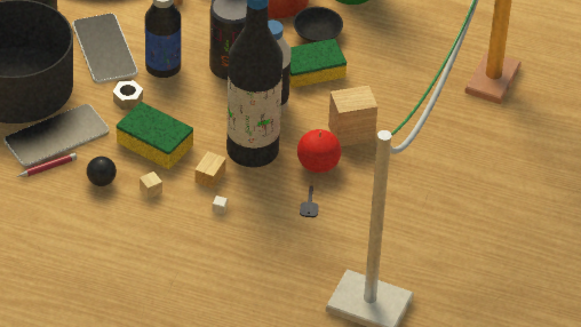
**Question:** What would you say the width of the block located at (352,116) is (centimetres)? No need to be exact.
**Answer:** about 7 centimeters

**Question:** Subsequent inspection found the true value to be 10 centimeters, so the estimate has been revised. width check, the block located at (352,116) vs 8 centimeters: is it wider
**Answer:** yes

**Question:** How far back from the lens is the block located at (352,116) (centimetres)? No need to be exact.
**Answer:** about 449 centimeters

